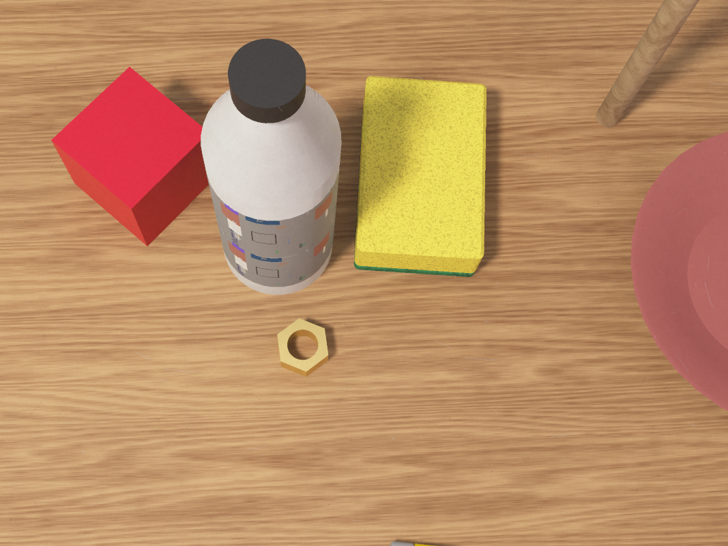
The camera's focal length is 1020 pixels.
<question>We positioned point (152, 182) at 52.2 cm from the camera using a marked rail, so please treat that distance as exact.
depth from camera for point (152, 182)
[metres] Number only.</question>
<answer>0.522</answer>
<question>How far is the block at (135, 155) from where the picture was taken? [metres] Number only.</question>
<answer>0.526</answer>
